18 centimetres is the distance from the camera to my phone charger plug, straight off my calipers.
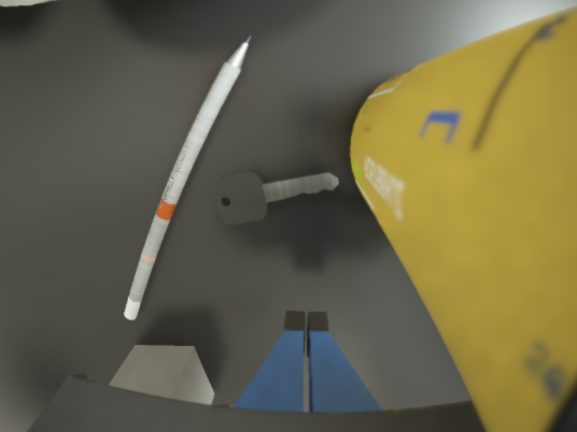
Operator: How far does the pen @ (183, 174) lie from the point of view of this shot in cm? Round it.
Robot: About 12 centimetres
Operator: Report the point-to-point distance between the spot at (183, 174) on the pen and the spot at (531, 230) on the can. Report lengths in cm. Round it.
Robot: About 12 centimetres
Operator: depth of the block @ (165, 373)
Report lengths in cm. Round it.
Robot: About 14 centimetres
